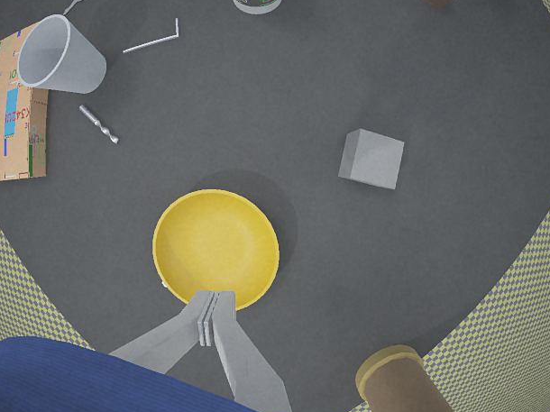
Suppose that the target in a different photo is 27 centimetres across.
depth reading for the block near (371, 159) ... 22.4 centimetres
